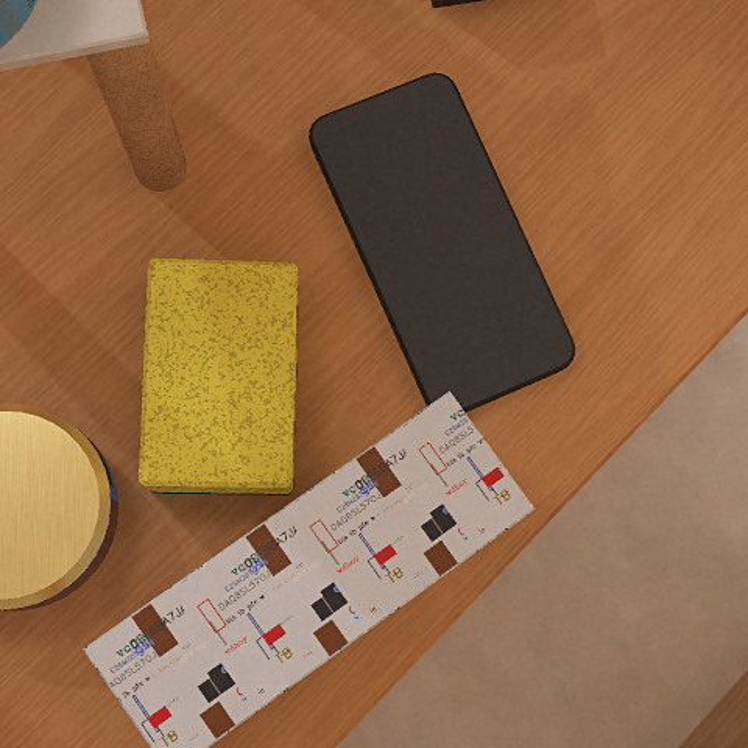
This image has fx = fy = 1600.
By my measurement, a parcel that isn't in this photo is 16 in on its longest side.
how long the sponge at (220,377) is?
I'd say 4 in.
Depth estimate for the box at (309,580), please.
About 24 in.
